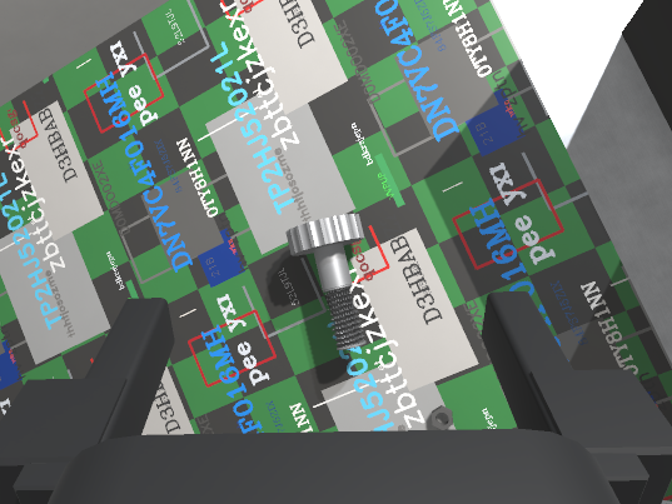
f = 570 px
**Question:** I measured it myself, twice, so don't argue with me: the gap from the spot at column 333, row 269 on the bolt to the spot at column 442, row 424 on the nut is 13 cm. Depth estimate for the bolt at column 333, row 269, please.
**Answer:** Approx. 37.4 cm.

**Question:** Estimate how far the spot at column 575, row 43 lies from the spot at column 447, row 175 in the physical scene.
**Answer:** Approx. 95 cm.

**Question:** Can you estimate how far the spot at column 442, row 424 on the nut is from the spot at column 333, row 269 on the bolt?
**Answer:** 13 cm.

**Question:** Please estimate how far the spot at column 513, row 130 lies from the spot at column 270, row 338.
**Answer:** Approx. 22.3 cm.

